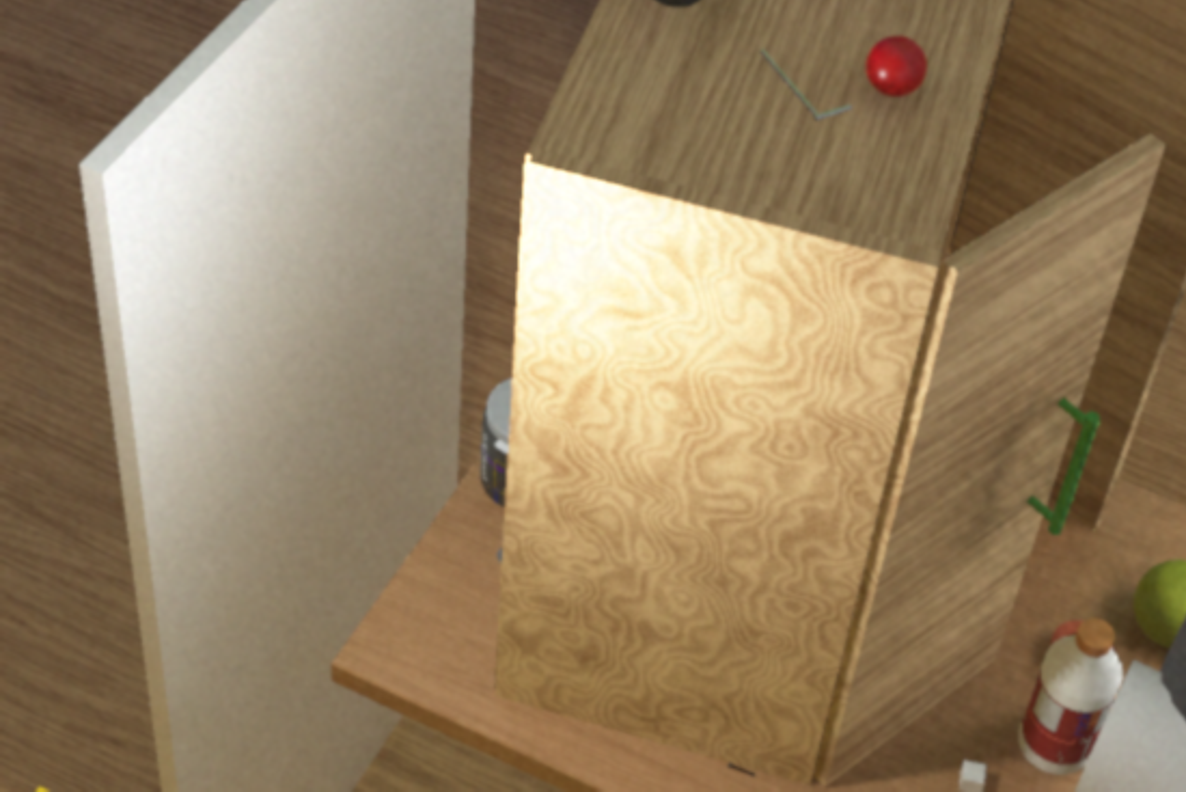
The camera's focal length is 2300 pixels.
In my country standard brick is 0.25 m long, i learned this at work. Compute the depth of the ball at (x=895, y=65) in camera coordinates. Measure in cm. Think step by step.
Real size ≈ 4.1 cm
Edge pixels: (874, 87), (917, 45)
Apparent size = √((917 − 874)² + (87 − 45)²) = 60 px
Depth = focal length × real size ÷ apparent size = 2300 × 4.1 ÷ 60 = 157.2 cm
